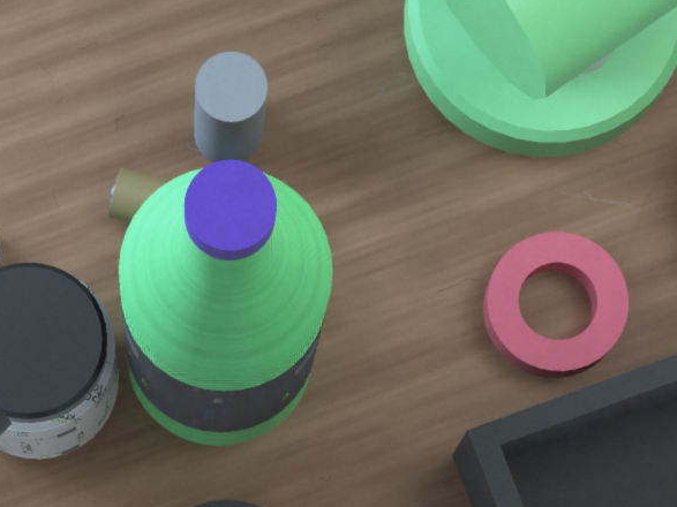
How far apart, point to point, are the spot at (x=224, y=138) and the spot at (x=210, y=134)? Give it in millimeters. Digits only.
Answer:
6
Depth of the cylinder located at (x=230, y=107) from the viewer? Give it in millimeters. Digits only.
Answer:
1341
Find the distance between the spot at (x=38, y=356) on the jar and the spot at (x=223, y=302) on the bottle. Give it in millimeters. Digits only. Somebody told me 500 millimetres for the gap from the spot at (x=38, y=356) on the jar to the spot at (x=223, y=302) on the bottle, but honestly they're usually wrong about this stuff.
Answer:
142
